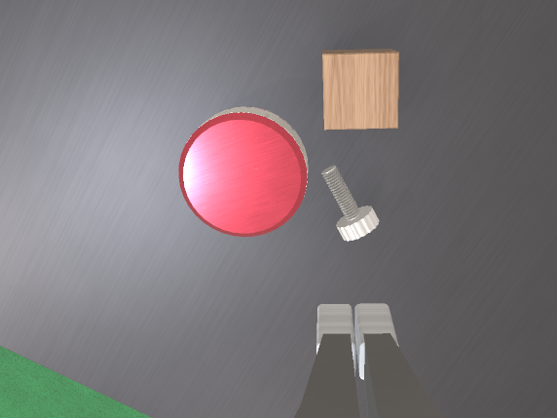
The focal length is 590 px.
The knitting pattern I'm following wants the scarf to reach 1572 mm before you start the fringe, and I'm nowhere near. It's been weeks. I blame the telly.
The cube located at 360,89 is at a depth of 353 mm.
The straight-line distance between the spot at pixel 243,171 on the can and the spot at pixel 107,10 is 140 mm.
